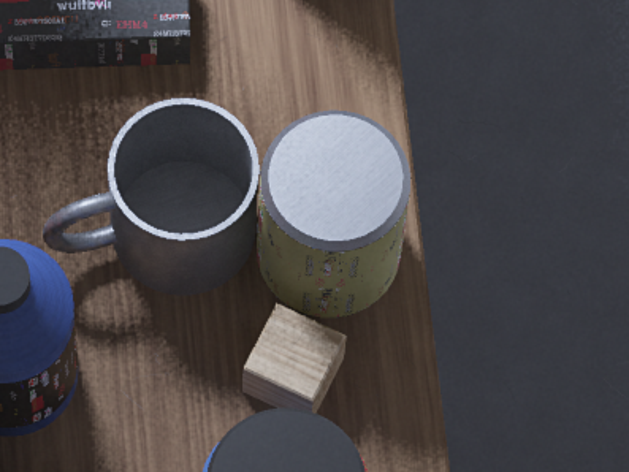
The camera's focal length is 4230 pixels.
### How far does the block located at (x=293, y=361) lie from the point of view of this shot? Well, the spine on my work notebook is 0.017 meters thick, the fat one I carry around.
2.12 meters.

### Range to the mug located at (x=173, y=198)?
2.18 meters.

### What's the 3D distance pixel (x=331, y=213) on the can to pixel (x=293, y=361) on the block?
0.09 meters.

